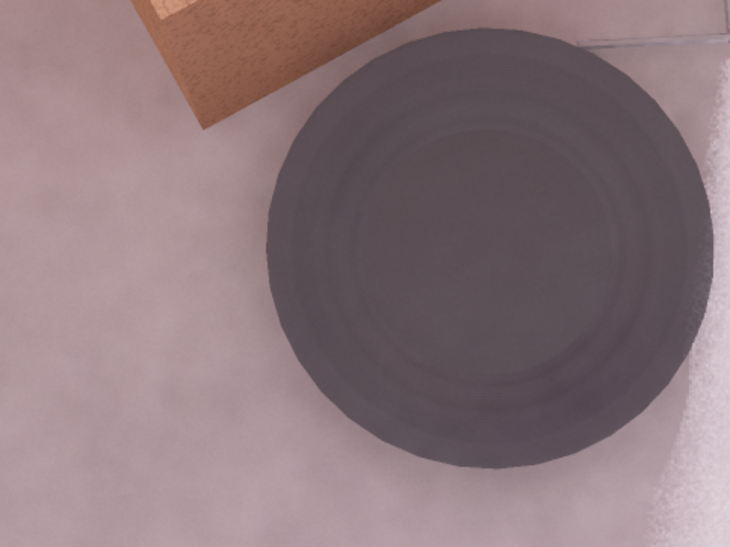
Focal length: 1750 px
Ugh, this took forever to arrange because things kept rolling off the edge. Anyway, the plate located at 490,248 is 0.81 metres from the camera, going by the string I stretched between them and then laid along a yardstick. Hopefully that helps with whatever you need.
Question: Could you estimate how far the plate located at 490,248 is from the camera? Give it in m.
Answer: The depth is 0.81 metres.

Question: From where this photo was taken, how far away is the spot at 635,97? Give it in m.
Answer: 0.804 metres from the camera.

